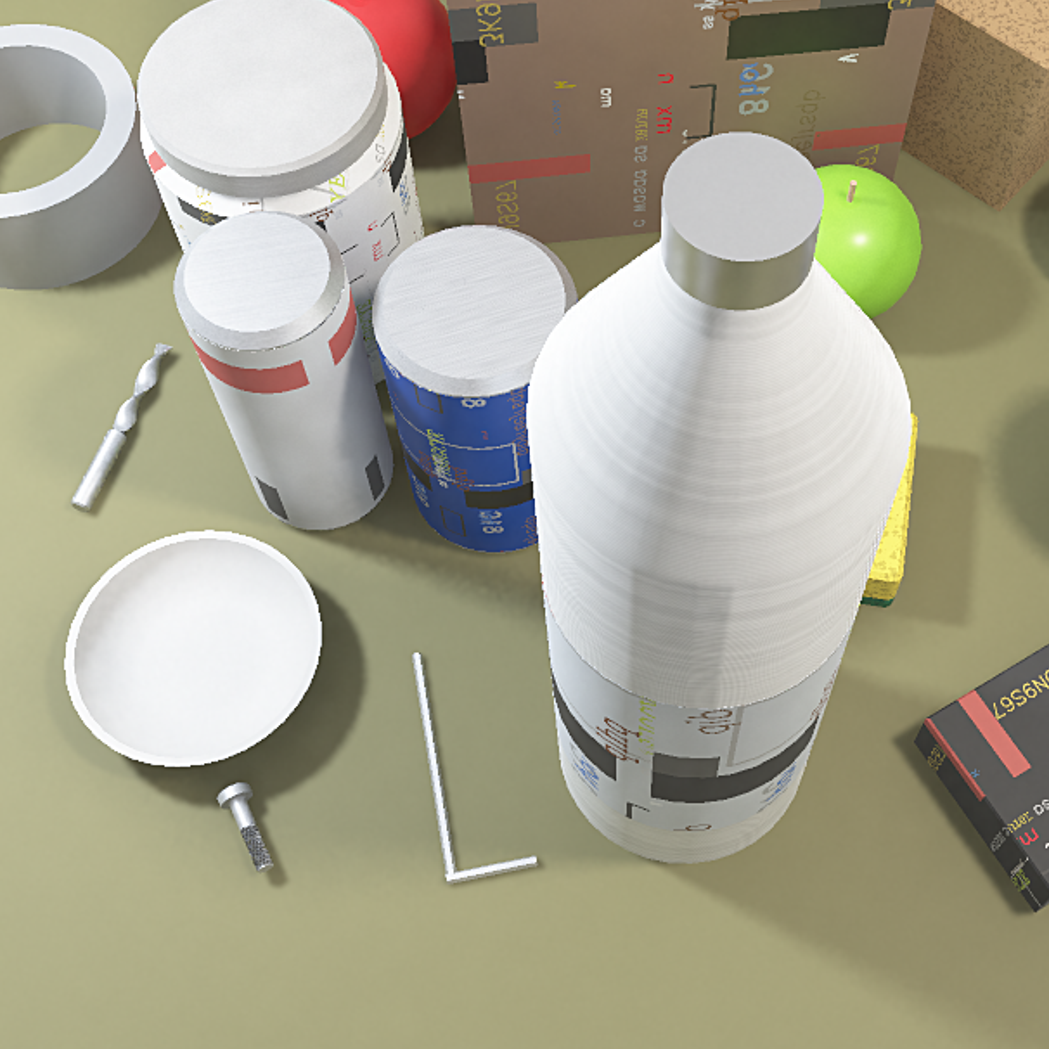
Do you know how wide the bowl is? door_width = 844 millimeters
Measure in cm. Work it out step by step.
Depth ≈ 56.6 cm
Opposite edges: (101, 740), (285, 556)
Size in pixels = sqrt((285 - 101)^2 + (740 - 556)^2) = 260 px
Focal length ≈ 1610 px
Real size = depth * size in pixels / focal length = 56.6 * 260 / 1610 = 9.1 cm
